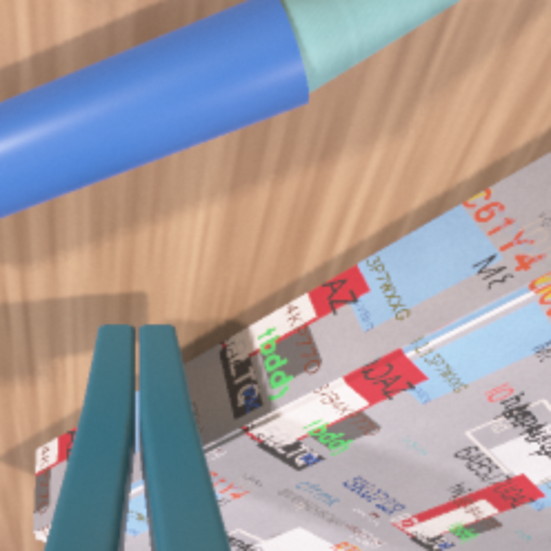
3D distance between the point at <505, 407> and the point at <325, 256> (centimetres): 4.8
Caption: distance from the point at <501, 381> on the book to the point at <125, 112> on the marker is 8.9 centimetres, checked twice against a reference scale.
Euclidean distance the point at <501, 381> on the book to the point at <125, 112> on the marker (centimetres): 8.9
